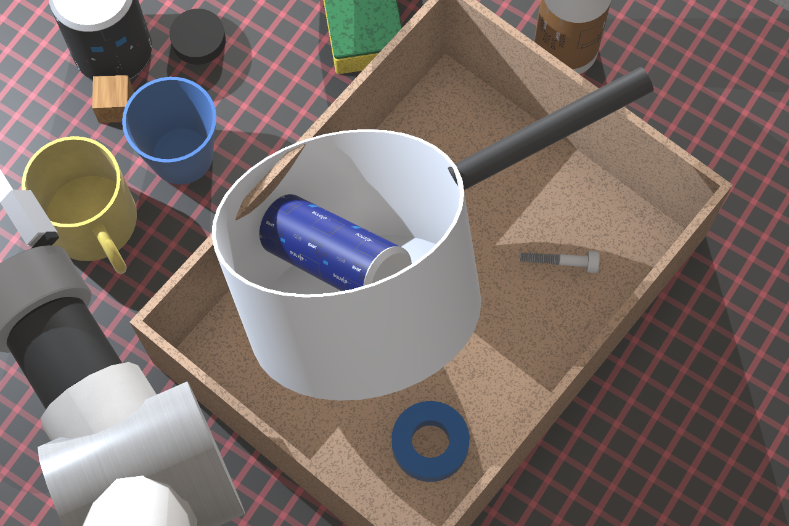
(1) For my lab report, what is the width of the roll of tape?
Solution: 6 centimeters, roughly.
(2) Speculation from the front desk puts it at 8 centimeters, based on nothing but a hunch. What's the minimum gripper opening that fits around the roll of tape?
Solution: It's about 6 centimeters across.
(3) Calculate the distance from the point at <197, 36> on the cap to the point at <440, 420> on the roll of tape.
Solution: Approximately 43 centimeters.
